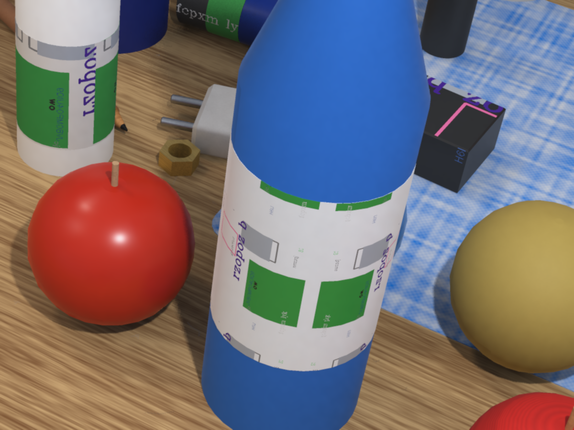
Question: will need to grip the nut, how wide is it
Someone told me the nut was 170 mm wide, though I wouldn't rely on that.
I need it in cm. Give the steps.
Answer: Distance from the camera ≈ 56.3 cm
Endpoints: (159, 157), (199, 157)
Size in pixels = 199 - 159 = 40 px
Focal length ≈ 1260 px
Actual size = distance from the camera · size in pixels / focal length = 56.3 · 40 / 1260 = 1.8 cm
